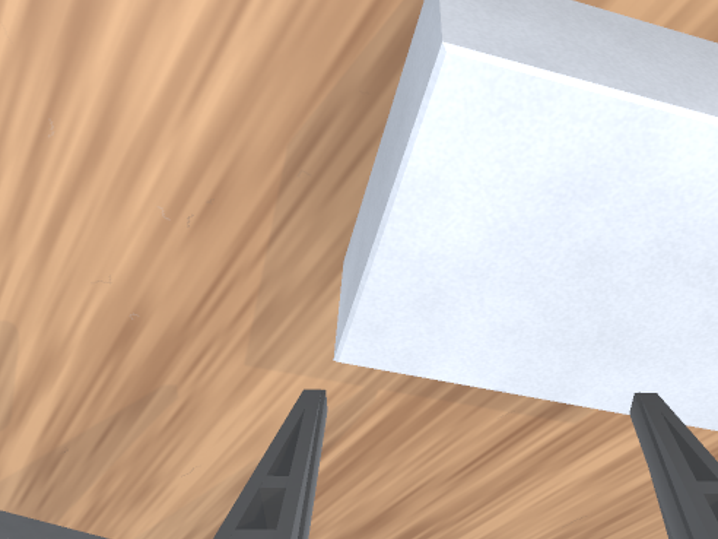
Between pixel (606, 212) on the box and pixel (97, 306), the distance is 11.9 centimeters.
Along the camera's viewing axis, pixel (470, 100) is 9 centimeters out.
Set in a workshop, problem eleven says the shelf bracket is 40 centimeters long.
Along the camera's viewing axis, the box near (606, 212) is 10.2 centimeters out.
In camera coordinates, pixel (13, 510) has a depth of 24.1 centimeters.
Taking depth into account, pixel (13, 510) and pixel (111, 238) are 14.1 centimeters apart.
